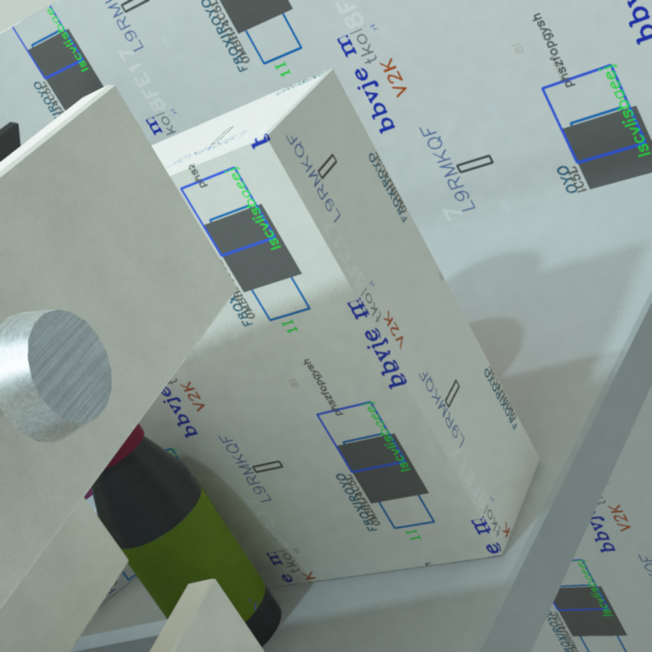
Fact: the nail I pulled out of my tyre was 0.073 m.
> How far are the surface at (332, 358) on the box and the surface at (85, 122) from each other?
0.18 m.
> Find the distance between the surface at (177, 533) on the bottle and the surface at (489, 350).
0.233 m.
